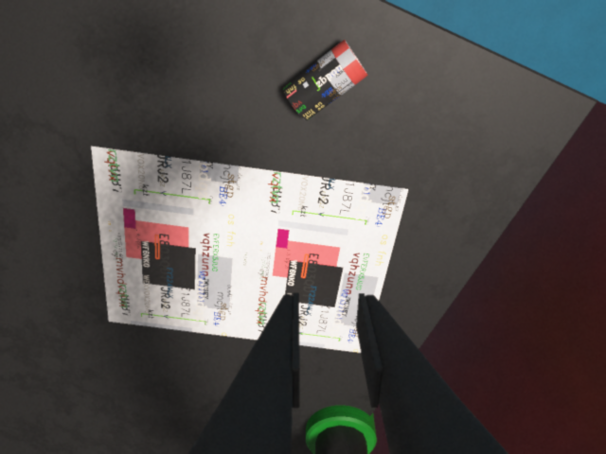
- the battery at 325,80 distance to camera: 0.344 meters
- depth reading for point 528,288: 0.803 meters
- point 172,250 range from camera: 0.462 meters
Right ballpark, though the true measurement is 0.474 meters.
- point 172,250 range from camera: 0.474 meters
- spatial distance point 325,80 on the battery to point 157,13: 0.149 meters
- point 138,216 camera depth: 0.456 meters
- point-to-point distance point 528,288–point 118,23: 0.782 meters
